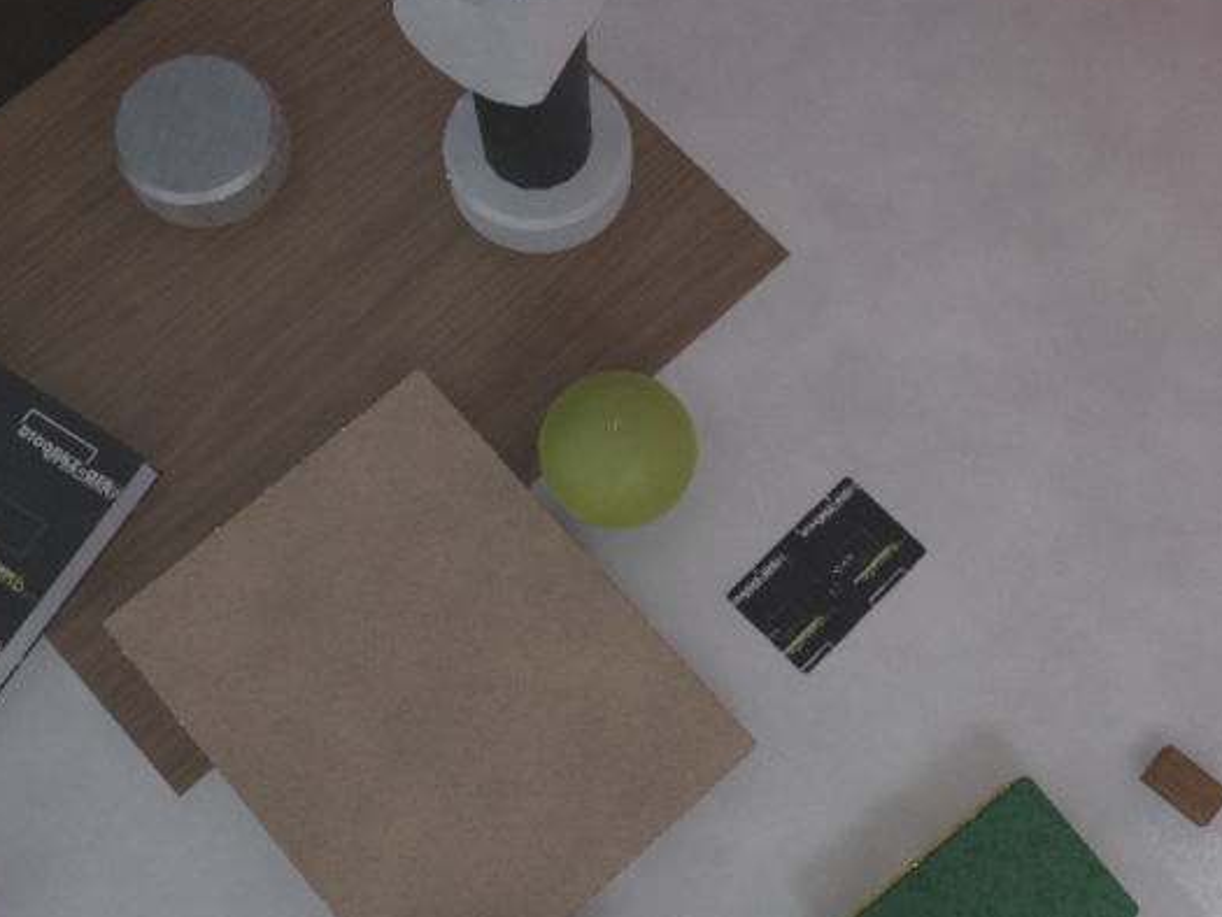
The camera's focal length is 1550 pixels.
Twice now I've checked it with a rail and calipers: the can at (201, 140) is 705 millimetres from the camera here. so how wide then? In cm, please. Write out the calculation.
Depth = 70.5 cm, as given
Endpoints: (127, 177), (276, 102)
Size in pixels = sqrt((276 - 127)^2 + (177 - 102)^2) = 167 px
True size = depth * size in pixels / focal length = 70.5 * 167 / 1550 = 7.6 cm
